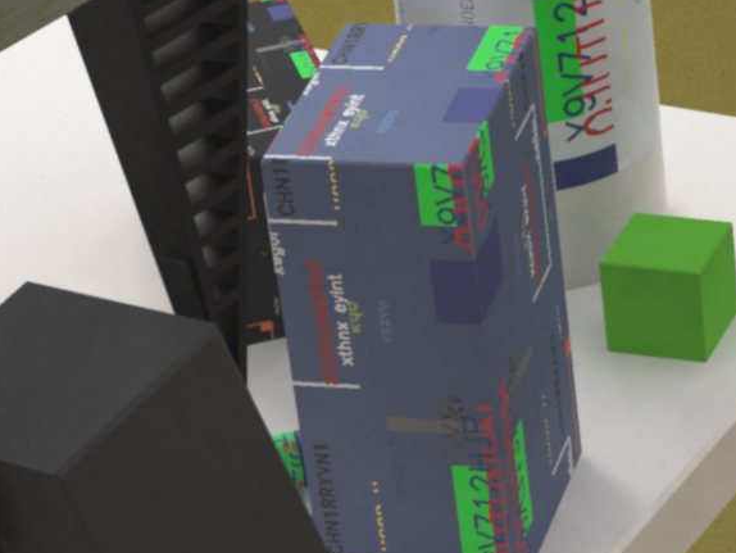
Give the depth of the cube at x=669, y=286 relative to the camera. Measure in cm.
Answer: ~134.4 centimeters
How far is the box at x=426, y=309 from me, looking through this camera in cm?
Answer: ~119.4 centimeters
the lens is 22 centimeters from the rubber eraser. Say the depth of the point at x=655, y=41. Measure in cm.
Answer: ~299.6 centimeters
